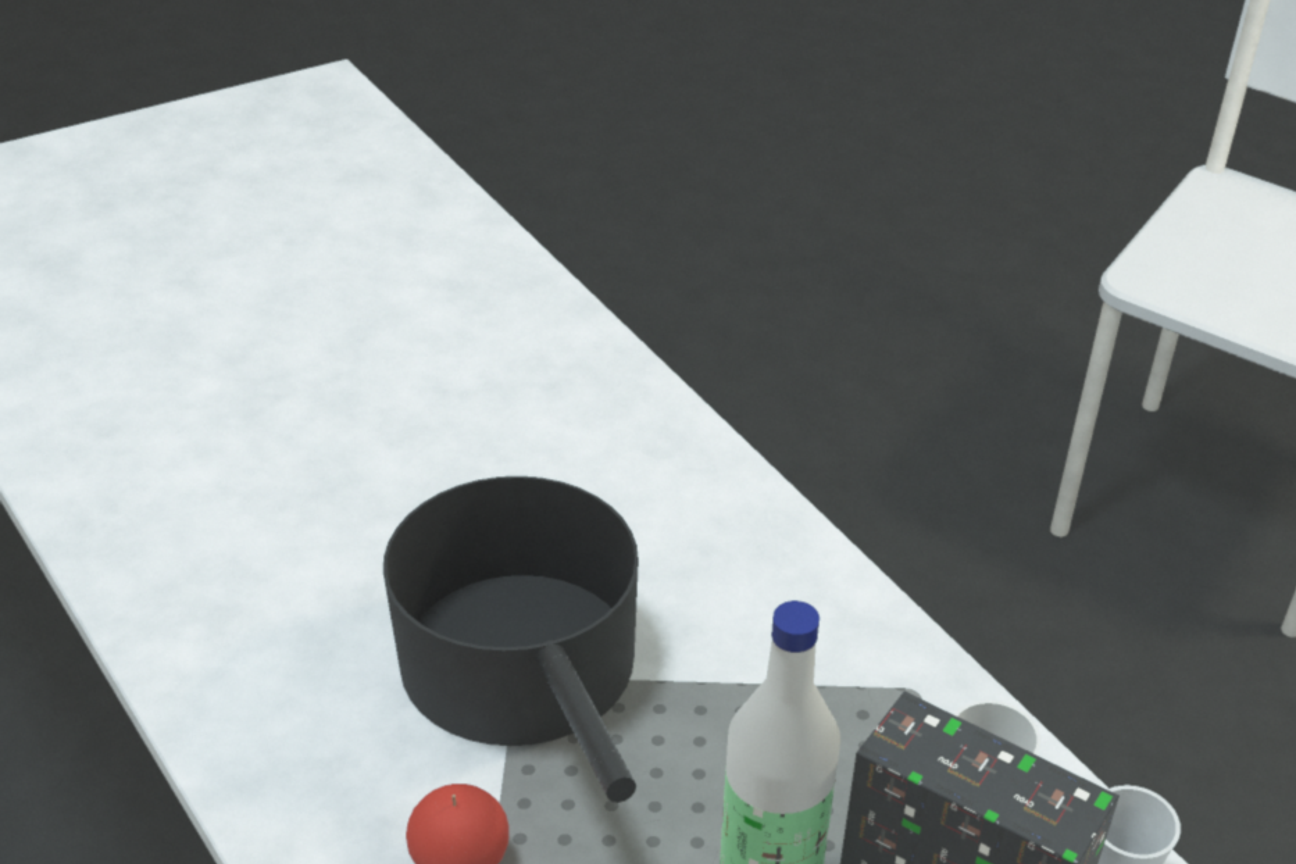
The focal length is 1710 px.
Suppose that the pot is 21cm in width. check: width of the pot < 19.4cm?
no
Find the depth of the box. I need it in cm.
The camera sees the box at a depth of 128.7cm.
